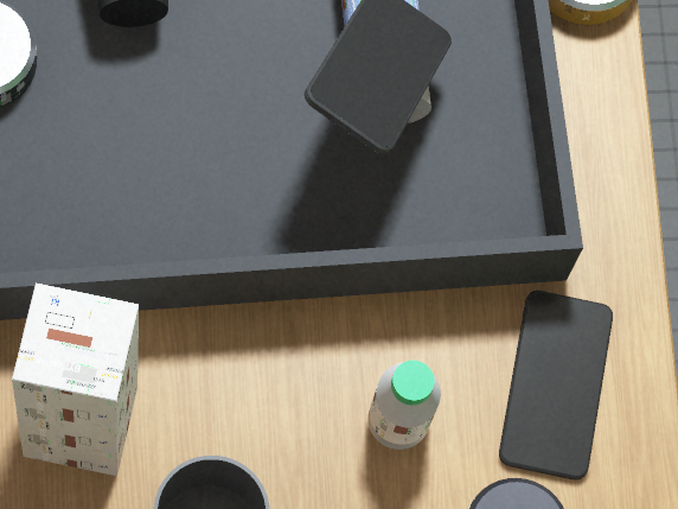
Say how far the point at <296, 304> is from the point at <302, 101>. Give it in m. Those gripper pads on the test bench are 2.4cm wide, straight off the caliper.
0.17
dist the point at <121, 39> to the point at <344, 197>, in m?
0.22
